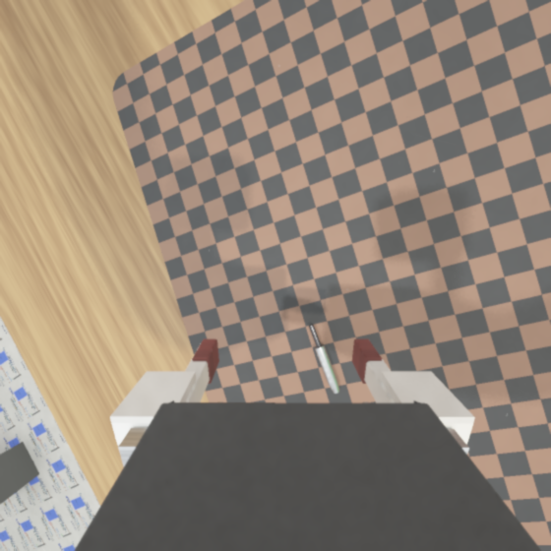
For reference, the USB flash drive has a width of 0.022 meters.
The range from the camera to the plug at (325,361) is 0.172 meters.
